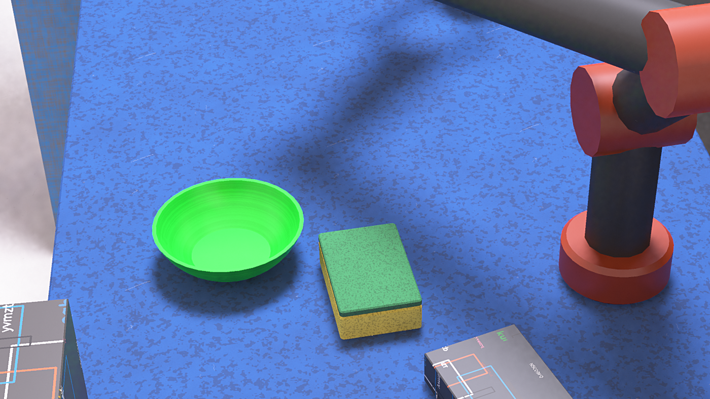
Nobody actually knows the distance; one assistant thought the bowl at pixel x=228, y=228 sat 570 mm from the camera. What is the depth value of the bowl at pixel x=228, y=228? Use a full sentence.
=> The bowl at pixel x=228, y=228 is at a depth of 1159 mm.
